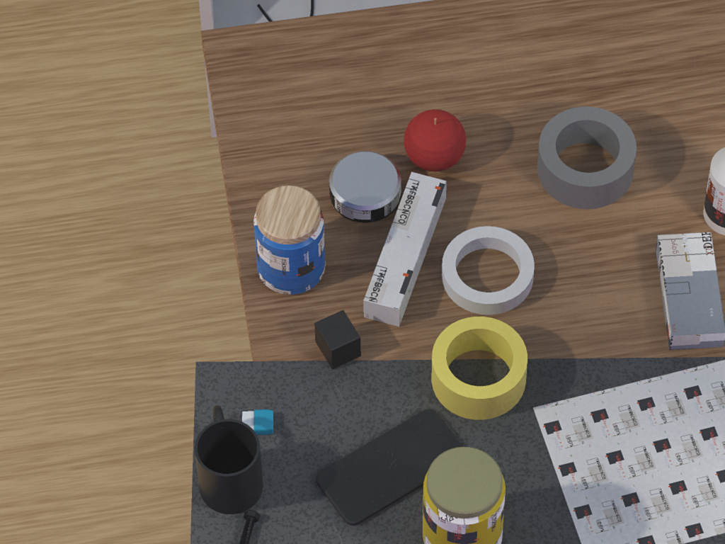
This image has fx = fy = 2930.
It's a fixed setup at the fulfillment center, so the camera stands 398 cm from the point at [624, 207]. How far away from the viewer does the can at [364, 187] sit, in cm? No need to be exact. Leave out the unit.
395
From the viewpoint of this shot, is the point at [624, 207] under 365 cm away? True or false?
False
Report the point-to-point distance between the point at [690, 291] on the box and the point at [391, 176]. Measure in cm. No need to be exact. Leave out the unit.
43
